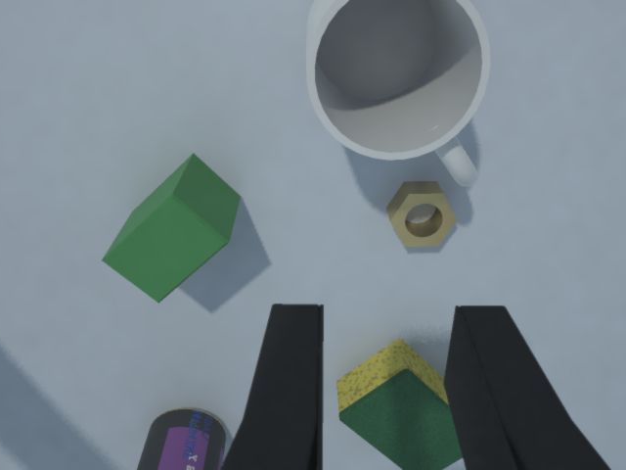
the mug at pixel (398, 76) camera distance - 27 cm
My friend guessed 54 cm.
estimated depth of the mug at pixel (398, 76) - 27 cm
